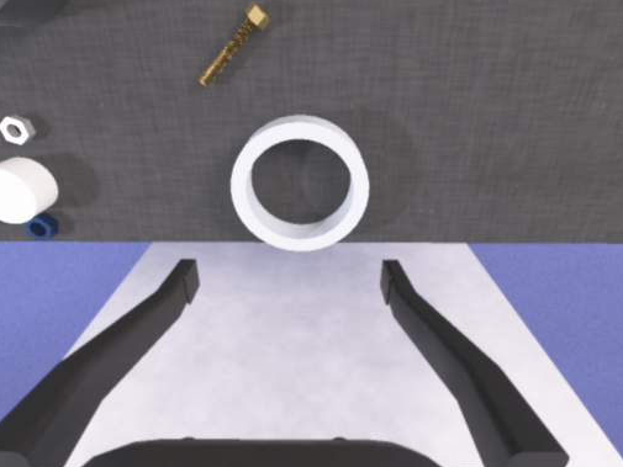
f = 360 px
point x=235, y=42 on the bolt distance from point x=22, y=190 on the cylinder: 18 cm
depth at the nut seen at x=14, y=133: 25 cm
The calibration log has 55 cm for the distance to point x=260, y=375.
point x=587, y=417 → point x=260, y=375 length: 46 cm
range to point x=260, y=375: 55 cm
